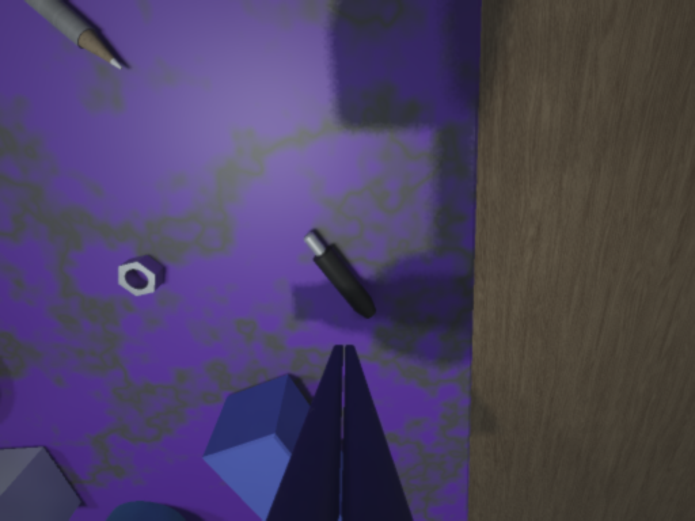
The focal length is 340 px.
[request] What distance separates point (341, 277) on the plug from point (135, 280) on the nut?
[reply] 3.9 inches
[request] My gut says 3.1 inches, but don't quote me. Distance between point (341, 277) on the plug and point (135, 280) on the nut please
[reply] 3.9 inches
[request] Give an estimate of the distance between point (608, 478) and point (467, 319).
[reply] 81.3 inches
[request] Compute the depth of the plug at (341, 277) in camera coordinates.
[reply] 6.1 inches
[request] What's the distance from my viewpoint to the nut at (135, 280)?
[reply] 6.4 inches
